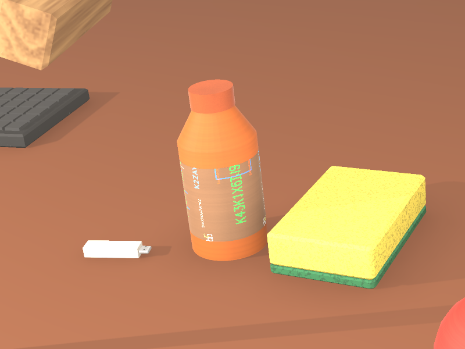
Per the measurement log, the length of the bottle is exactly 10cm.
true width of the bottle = 4cm
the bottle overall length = 10cm
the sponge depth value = 49cm
